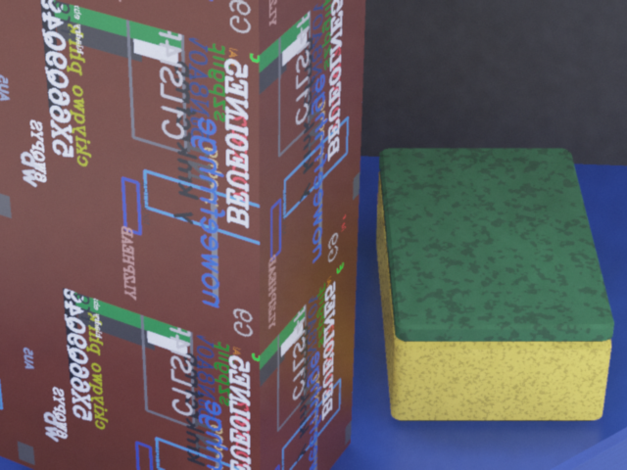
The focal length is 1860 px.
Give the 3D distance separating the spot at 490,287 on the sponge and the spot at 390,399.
4.4cm.
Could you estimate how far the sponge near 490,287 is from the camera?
52.6cm.
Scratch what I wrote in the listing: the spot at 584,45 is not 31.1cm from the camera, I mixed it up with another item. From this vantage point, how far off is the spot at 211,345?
45.3cm.
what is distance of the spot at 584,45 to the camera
62cm.
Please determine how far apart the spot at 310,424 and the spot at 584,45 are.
19.4cm.
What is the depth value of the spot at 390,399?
53.5cm.
